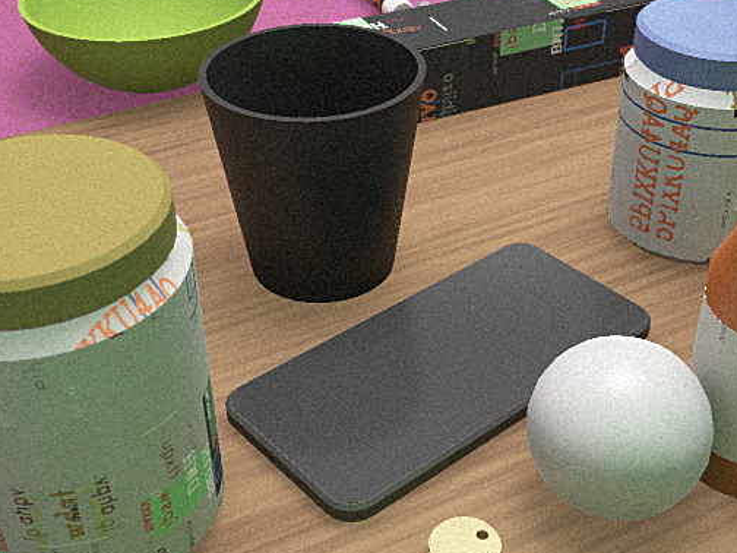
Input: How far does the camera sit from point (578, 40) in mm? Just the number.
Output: 580
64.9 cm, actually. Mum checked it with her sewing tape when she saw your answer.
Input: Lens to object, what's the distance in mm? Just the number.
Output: 649
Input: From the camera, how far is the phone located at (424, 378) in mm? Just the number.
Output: 440
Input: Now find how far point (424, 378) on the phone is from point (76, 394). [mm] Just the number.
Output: 165
